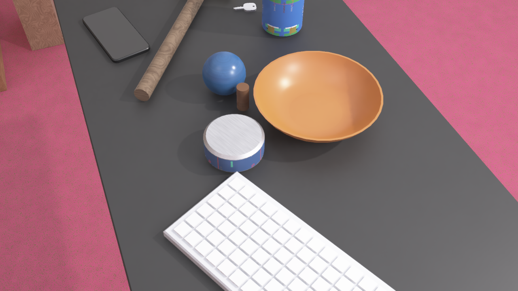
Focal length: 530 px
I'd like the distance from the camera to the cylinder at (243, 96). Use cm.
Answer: 79
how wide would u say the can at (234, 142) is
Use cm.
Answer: 8.2
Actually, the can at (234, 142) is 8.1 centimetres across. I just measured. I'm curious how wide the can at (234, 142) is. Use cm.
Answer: 8.1
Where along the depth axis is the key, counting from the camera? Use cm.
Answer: 96.5
